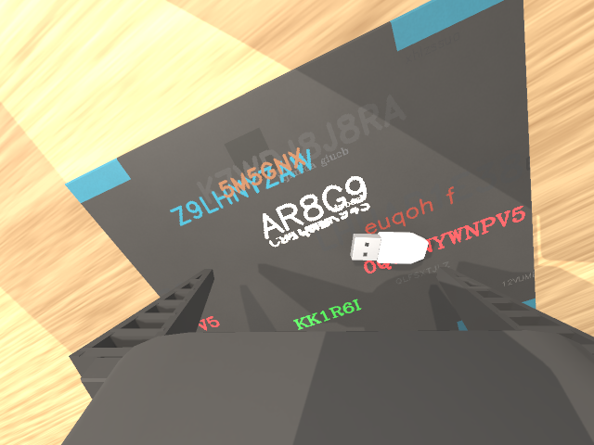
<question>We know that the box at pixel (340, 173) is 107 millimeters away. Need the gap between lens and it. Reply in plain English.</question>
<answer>The stated value is 107 millimeters.</answer>
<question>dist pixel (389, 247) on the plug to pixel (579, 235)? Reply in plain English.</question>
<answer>132 millimeters</answer>
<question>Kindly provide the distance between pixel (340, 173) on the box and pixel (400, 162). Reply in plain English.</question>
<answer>Straight line: 25 millimeters.</answer>
